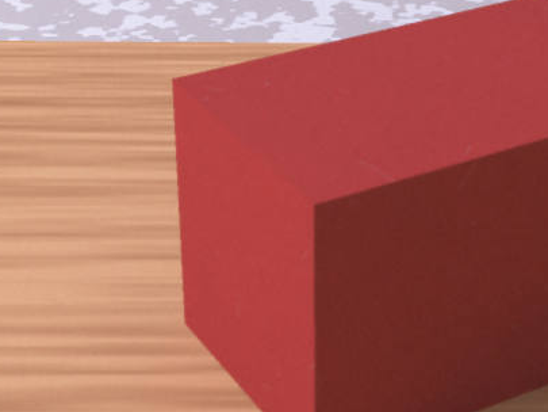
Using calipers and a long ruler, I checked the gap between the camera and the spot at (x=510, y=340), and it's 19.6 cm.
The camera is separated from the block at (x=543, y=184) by 18.7 cm.
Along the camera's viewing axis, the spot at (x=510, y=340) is 19.6 cm out.
